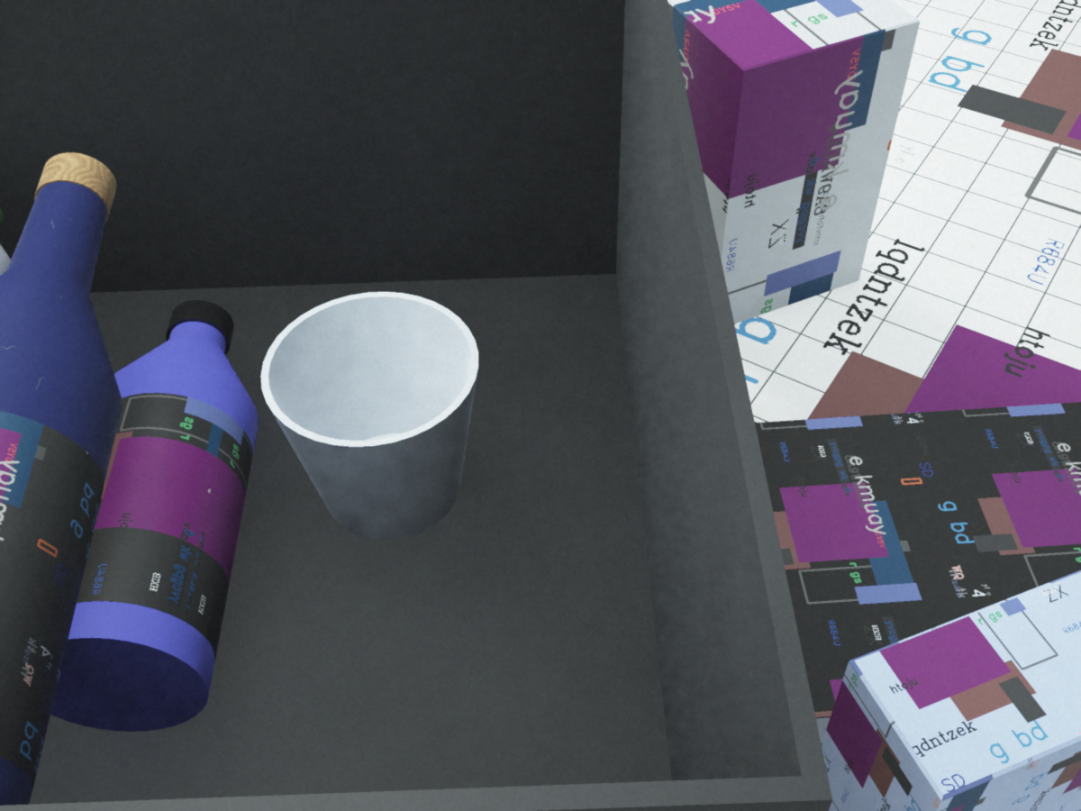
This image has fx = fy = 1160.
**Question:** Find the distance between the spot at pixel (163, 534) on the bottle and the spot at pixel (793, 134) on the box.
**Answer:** ~32.5 cm

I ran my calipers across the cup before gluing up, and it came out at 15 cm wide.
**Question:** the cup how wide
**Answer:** 15 cm

